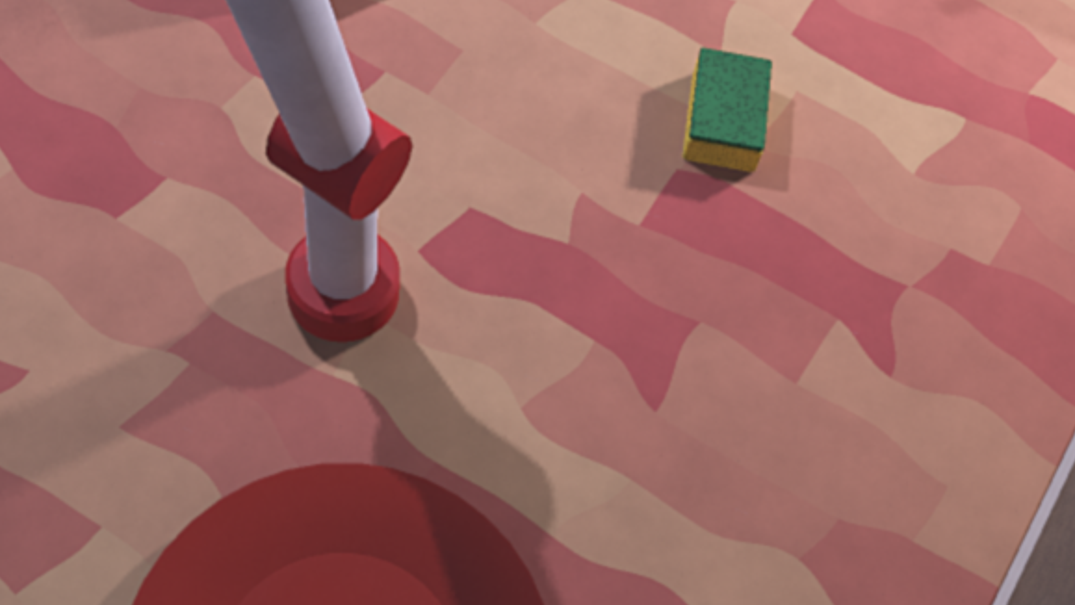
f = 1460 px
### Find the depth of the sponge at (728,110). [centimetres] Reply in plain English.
The depth is 109.6 centimetres.

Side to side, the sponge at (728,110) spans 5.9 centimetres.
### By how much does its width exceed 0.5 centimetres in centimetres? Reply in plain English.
That would be 5.4 centimetres.

